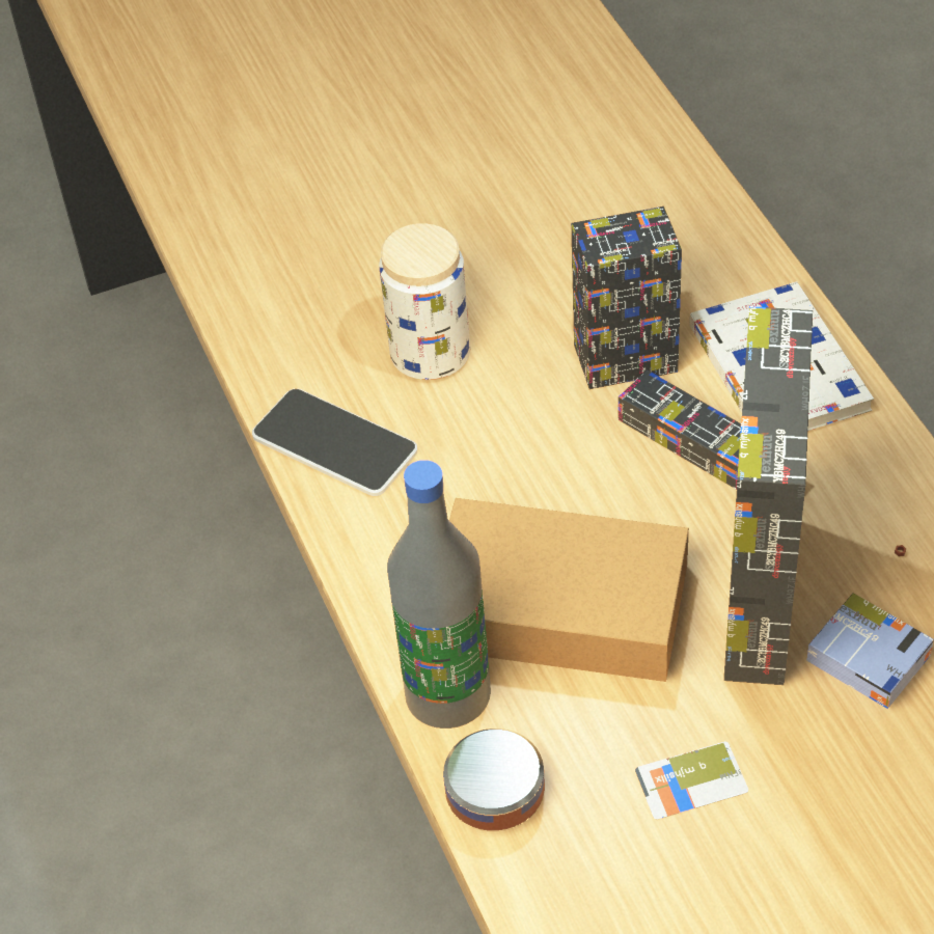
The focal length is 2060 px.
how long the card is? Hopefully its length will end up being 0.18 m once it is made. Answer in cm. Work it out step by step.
Depth ≈ 176.5 cm
Edges: (645, 794), (738, 766)
Size in pixels = √((738 − 645)² + (794 − 766)²) = 97 px
Actual size = depth × size in pixels ÷ focal length = 176.5 × 97 ÷ 2060 = 8.3 cm
